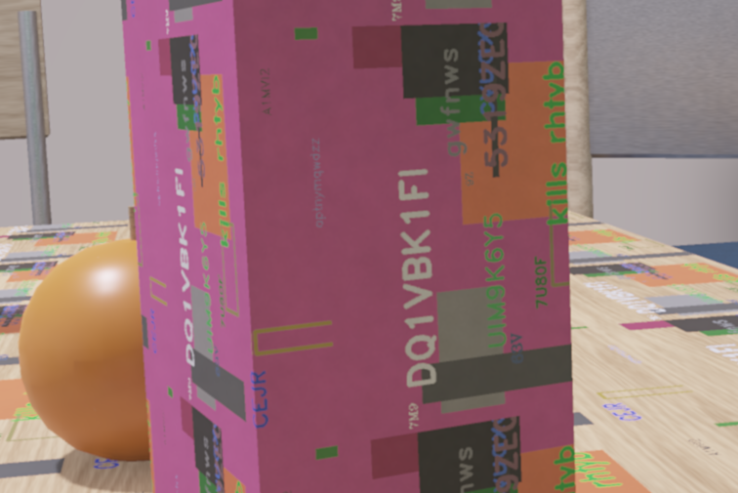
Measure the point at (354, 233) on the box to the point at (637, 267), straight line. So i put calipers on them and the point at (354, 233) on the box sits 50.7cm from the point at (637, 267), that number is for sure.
50.7cm
